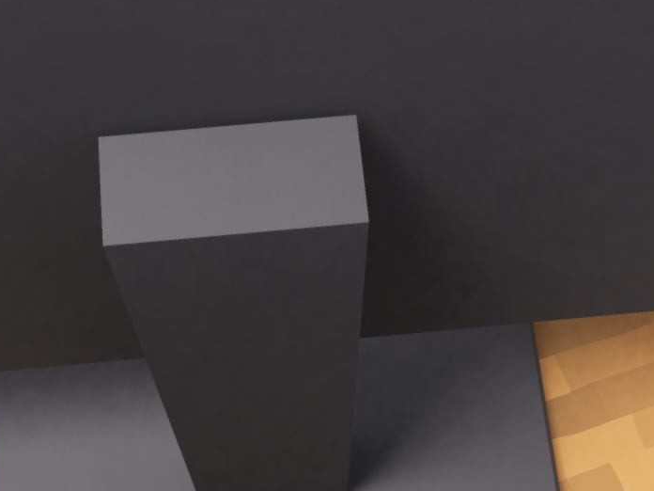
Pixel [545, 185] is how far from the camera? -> Around 13.8 inches
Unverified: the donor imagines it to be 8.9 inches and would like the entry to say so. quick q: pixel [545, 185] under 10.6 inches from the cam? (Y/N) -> N
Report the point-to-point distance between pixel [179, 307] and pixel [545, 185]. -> Around 3.8 inches
